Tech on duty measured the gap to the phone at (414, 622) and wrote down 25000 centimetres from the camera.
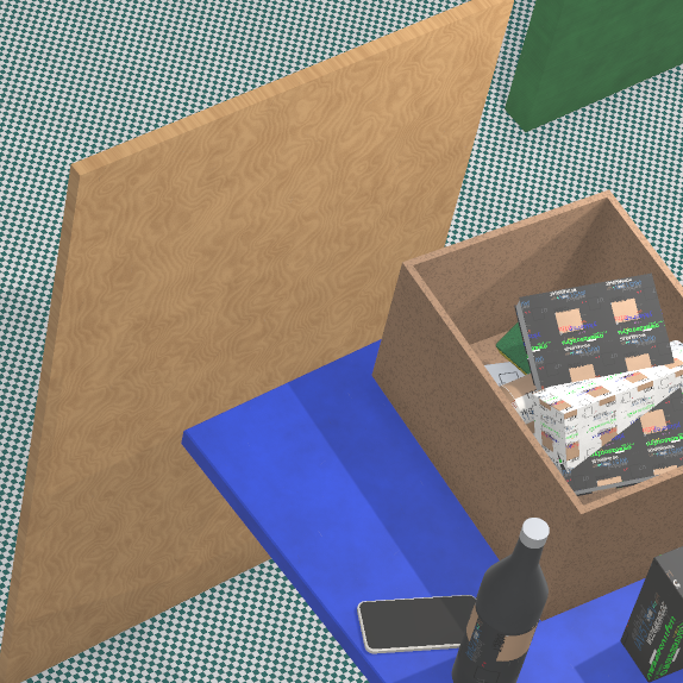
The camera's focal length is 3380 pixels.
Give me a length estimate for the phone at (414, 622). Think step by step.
25000 centimetres can't be right, so I'll go by the picture.
Distance from the camera ≈ 395.4 cm
Edges: (360, 627), (466, 621)
Apparent size = √((466 − 360)² + (627 − 621)²) = 106 px
Actual size = distance from the camera × apparent size ÷ focal length = 395.4 × 106 ÷ 3380 = 12.4 cm
